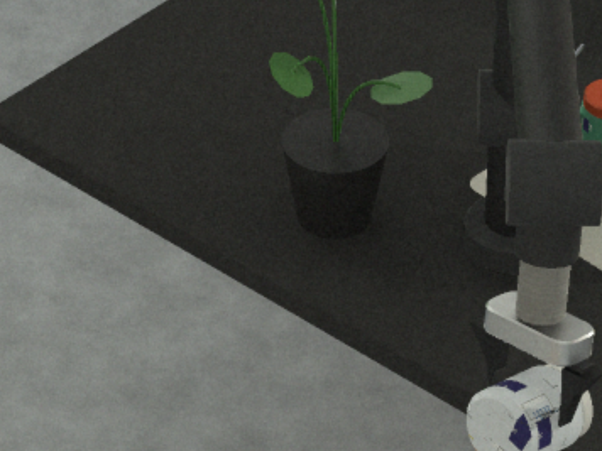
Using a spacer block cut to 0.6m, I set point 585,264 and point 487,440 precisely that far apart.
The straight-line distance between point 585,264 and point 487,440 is 0.6m.
